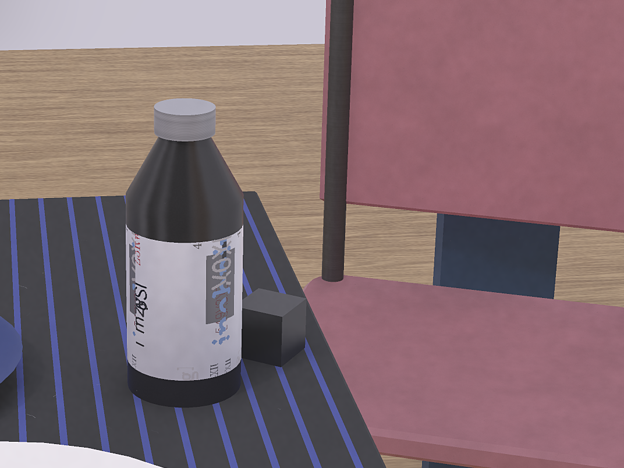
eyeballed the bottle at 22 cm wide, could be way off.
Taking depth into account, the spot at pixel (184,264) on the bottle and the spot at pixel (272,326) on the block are 8.8 cm apart.
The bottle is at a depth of 80.1 cm.
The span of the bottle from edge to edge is 5.7 cm.
